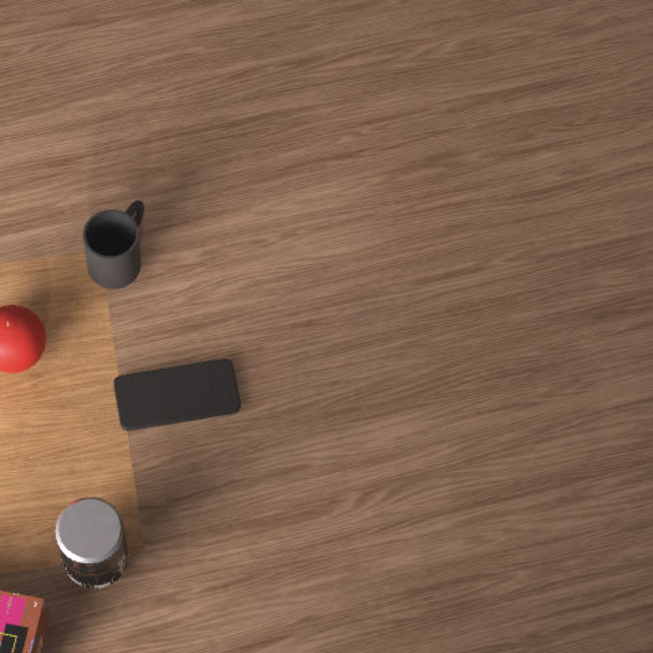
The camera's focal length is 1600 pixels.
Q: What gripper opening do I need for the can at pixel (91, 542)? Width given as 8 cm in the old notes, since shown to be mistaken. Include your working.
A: Depth: about 170.2 cm
Endpoints: (59, 549), (123, 536)
Size in the image = sqrt((123 - 59)^2 + (549 - 536)^2) = 65 px
Physical size = depth * size in the image / focal length = 170.2 * 65 / 1600 = 6.9 cm
